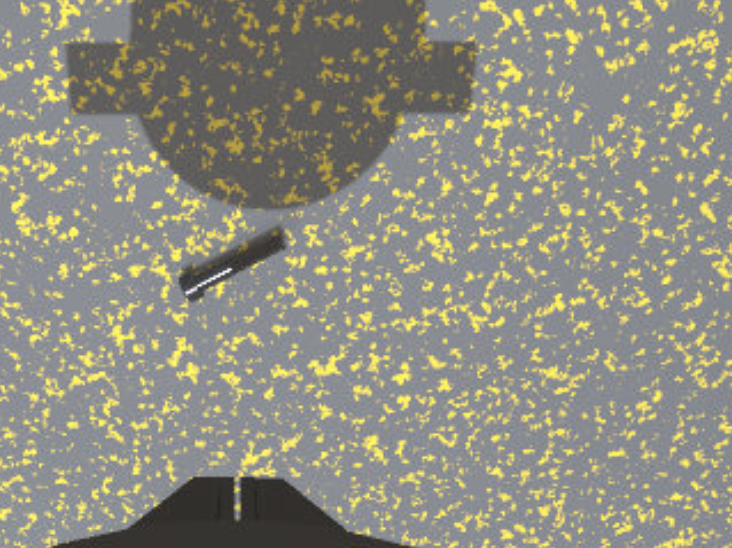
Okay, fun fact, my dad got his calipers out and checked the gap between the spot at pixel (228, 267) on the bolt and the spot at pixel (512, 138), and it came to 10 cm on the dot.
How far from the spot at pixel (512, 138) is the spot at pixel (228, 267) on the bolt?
It comes to 10 cm.
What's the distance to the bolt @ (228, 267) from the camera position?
Depth: 24.5 cm.
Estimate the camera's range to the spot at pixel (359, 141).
The camera is 24.7 cm from the spot at pixel (359, 141).
